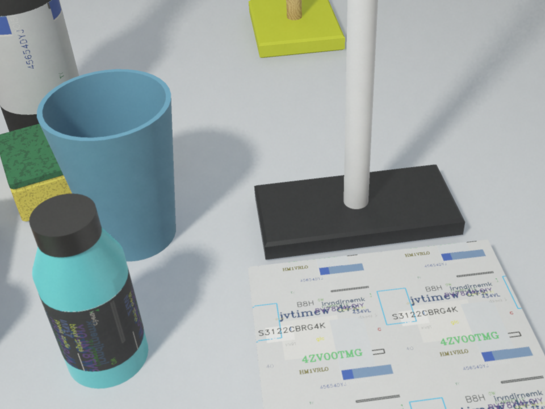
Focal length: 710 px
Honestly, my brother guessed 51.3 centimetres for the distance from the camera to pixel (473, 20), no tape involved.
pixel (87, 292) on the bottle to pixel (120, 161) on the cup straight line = 8.6 centimetres
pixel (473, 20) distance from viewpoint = 68.1 centimetres
